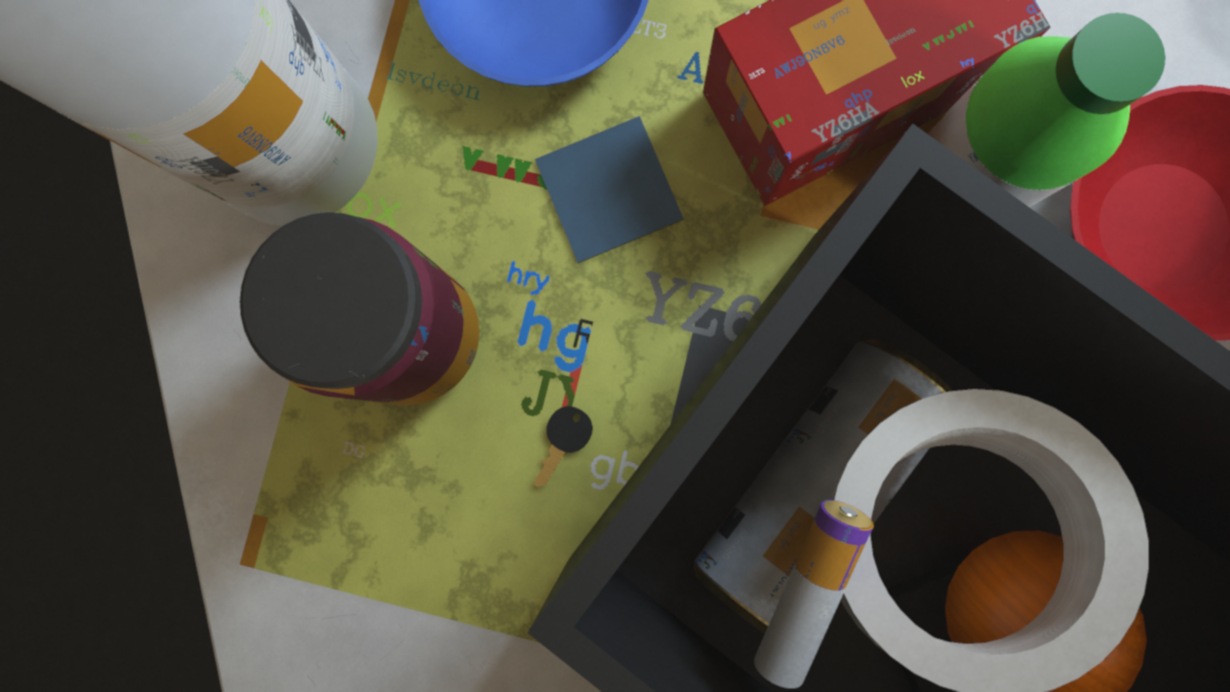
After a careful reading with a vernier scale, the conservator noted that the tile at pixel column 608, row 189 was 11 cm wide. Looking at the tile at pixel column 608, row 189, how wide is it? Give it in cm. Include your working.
True size ≈ 11.0 cm (from the question)
So the width is 11.0 cm.
